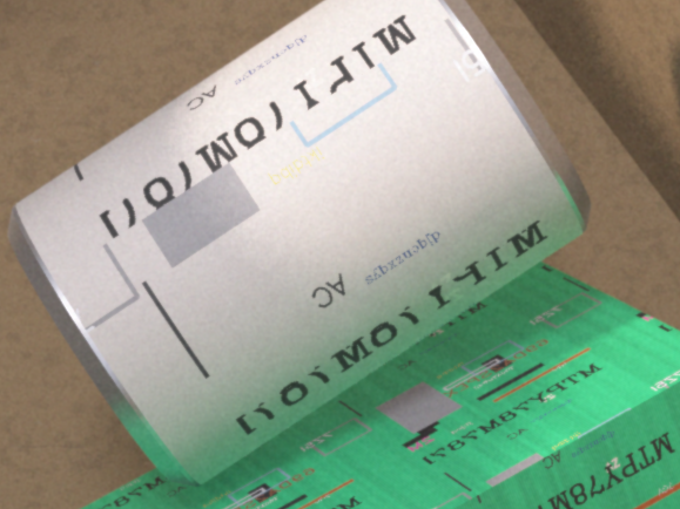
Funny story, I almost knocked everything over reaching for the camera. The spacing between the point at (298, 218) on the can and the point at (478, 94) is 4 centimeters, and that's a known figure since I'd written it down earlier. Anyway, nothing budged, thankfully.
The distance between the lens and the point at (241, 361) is 61 centimeters.
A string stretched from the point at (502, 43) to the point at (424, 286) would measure 15 centimeters.
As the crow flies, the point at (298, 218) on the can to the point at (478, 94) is 4 centimeters.
